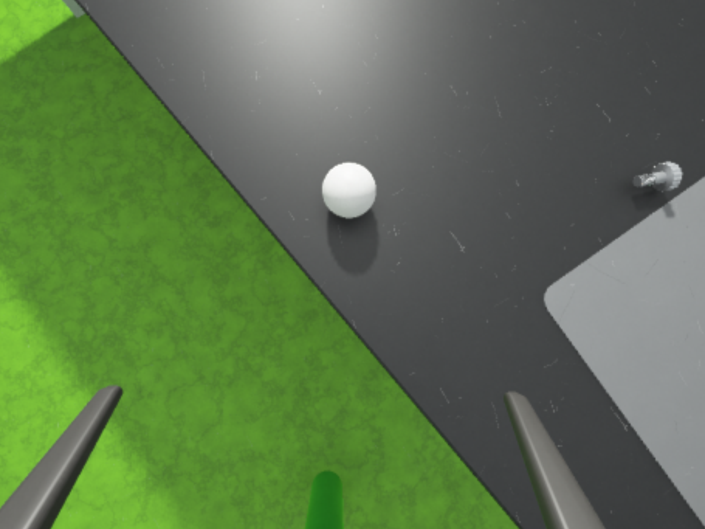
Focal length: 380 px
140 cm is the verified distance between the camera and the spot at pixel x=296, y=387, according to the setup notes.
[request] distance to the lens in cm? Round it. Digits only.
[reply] 140
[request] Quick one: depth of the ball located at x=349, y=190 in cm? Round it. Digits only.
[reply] 34
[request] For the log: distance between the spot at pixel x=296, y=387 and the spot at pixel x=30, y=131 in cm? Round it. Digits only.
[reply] 146
